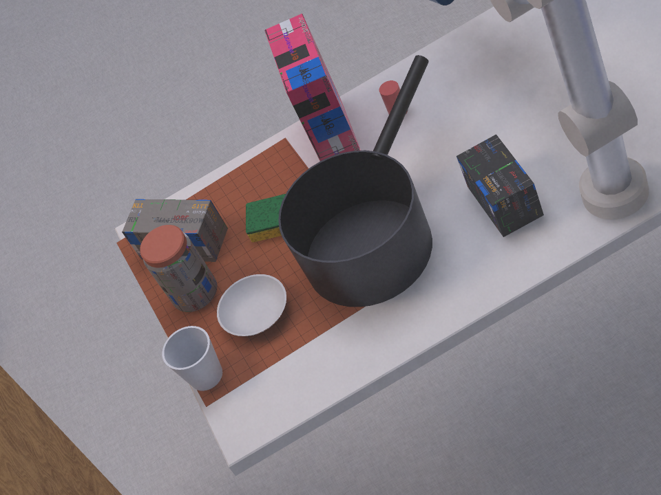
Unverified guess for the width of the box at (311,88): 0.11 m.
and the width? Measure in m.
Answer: 0.07
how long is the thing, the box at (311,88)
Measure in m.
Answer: 0.22
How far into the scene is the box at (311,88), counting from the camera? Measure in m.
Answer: 1.93
